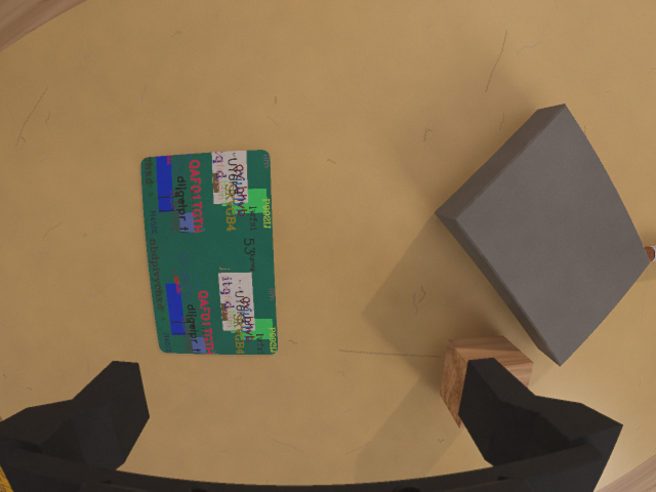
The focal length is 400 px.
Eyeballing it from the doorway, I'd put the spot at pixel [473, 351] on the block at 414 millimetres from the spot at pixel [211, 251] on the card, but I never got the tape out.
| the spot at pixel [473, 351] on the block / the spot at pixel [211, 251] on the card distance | 117 millimetres |
